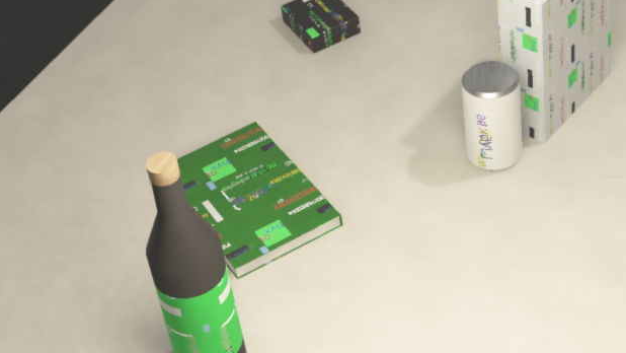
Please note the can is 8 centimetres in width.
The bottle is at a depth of 176 centimetres.
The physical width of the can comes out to 8 centimetres.
